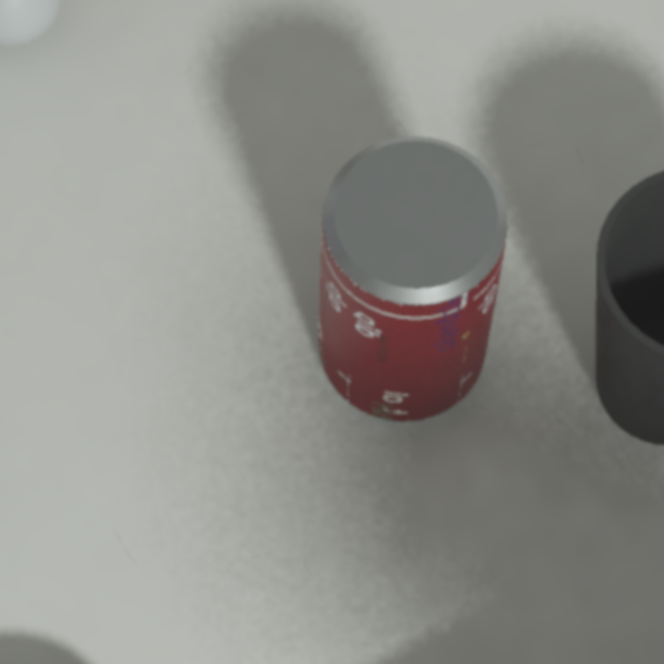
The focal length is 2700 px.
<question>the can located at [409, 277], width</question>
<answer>6.4 cm</answer>
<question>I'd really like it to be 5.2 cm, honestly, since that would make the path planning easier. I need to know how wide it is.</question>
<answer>6.4 cm</answer>
